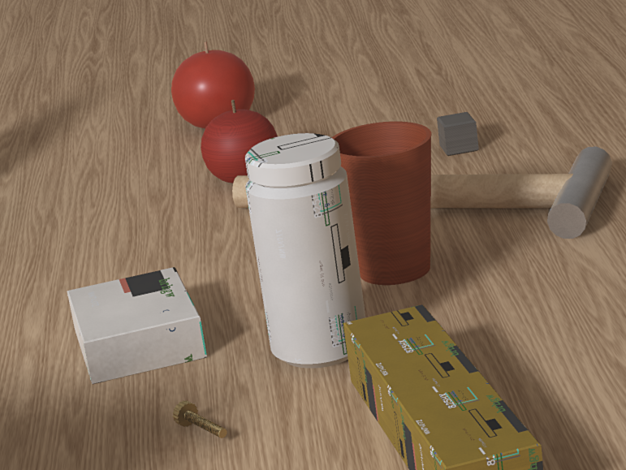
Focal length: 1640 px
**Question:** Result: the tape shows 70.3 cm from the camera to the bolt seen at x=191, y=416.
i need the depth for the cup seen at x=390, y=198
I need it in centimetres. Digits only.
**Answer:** 79.5

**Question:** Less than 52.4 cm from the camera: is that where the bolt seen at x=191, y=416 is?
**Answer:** No.

